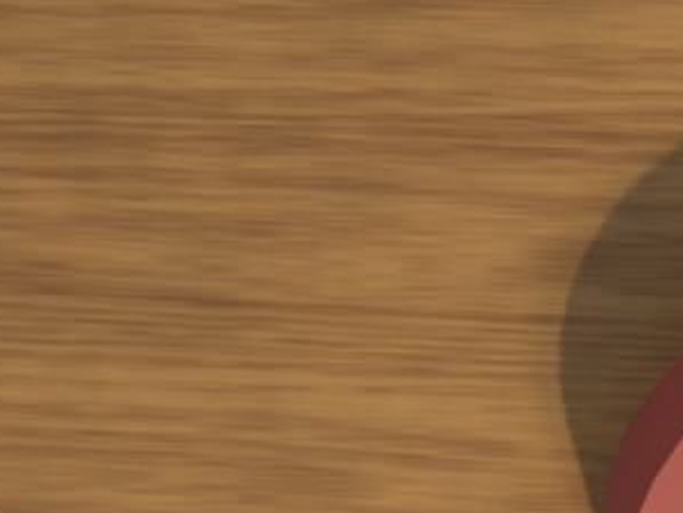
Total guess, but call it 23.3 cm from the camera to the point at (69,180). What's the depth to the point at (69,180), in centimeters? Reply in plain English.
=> It's about 24.4 cm away.
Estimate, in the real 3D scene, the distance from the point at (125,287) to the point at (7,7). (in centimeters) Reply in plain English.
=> Approximately 6.4 cm.
